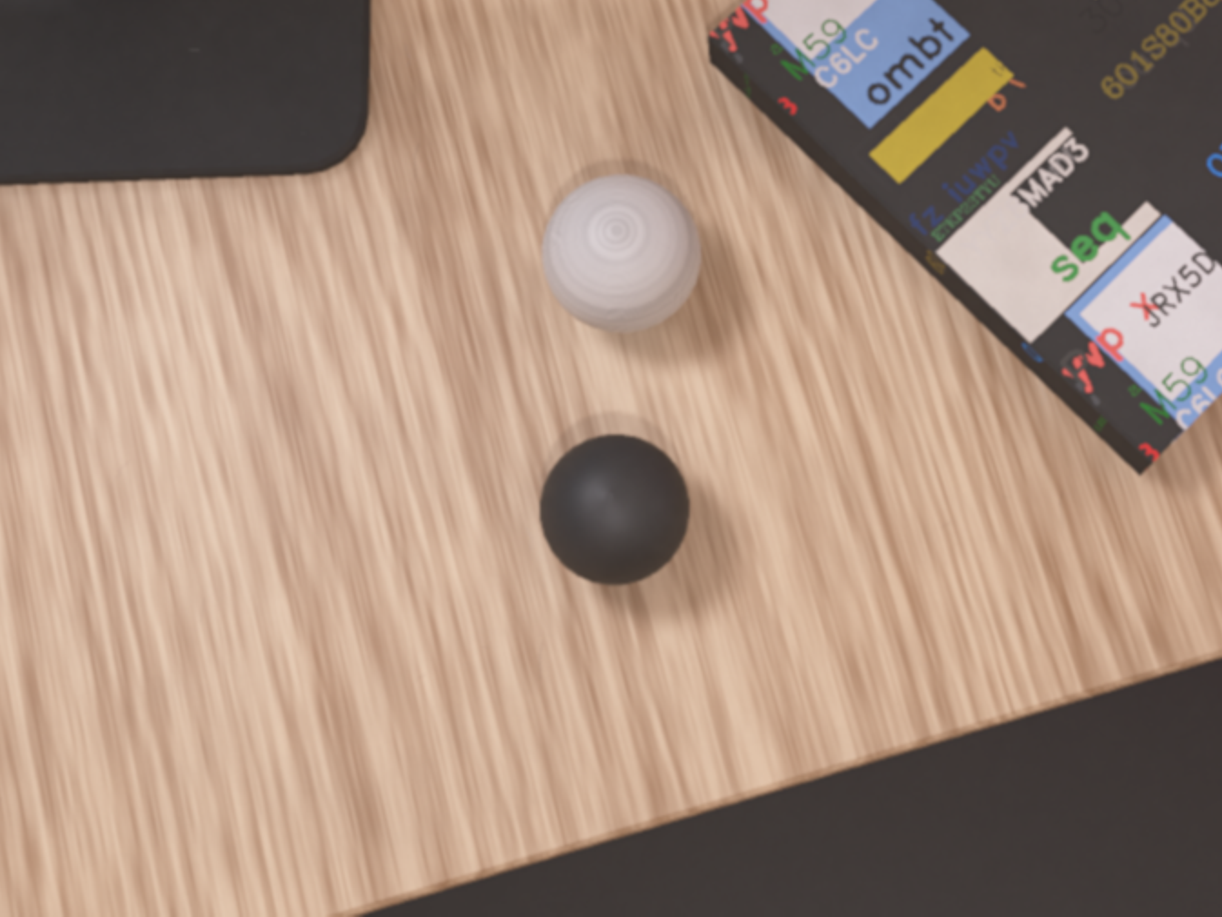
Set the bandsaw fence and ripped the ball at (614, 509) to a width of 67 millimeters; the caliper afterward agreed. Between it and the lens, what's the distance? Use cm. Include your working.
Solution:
Physical span ≈ 6.7 cm (your figure)
Edges: (540, 510), (689, 510)
Apparent span = 689 - 540 = 149 px
Focal length ≈ 2110 px
Depth = focal length · physical span / apparent span = 2110 · 6.7 / 149 = 94.9 cm
